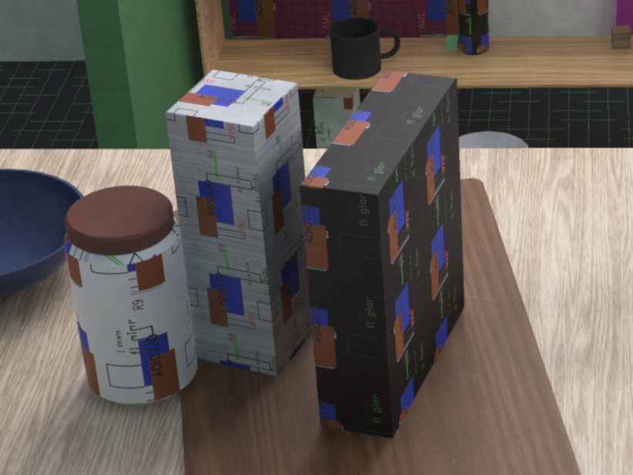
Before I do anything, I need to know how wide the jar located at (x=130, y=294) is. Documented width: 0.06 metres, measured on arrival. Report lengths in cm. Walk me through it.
Physical span ≈ 6.0 cm (from the question)
So the width is 6.0 cm.
